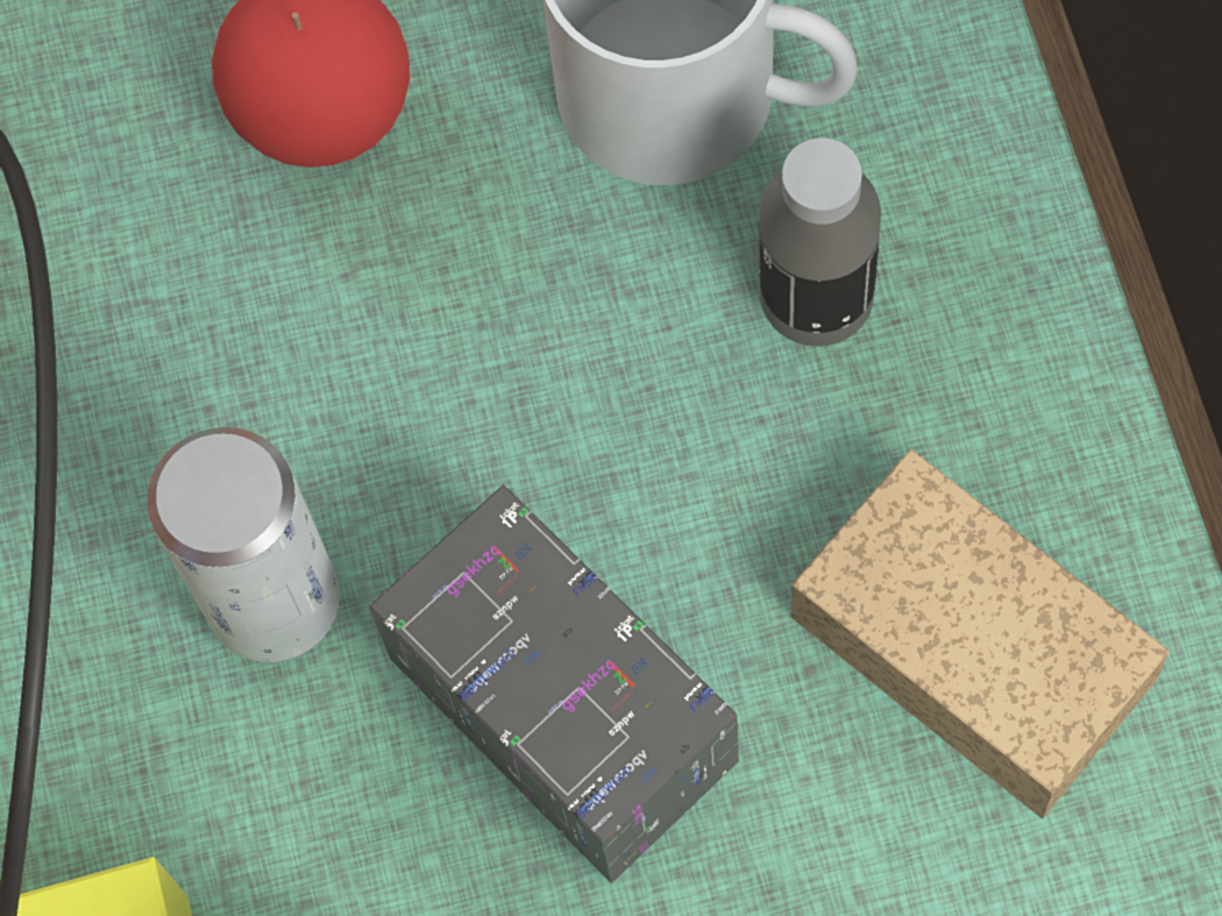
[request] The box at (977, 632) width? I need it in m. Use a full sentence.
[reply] For the box at (977, 632), the width is 0.081 m.
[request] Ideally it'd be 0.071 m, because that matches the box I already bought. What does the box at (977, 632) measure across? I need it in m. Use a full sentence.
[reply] For the box at (977, 632), the width is 0.081 m.
